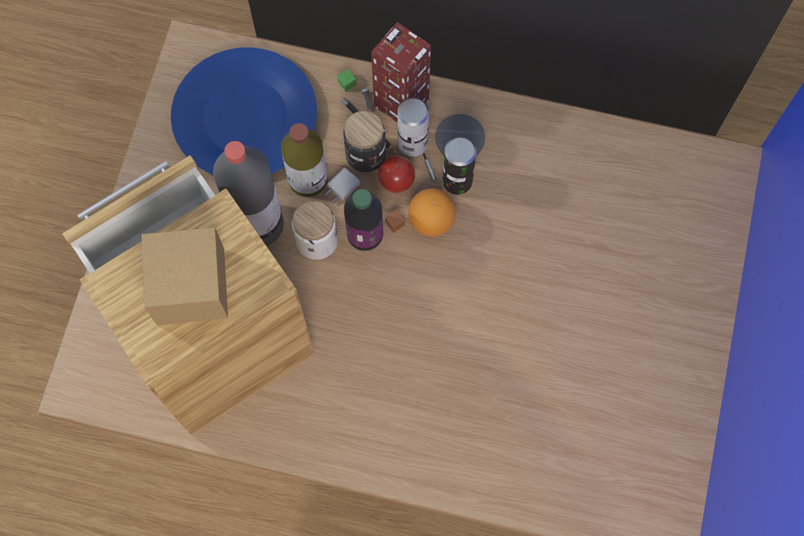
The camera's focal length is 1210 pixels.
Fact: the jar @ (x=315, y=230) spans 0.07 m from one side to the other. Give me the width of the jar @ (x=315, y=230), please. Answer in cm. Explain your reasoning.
Physical size ≈ 7.0 cm (given)
No estimate is needed, so the answer is 7.0 cm.
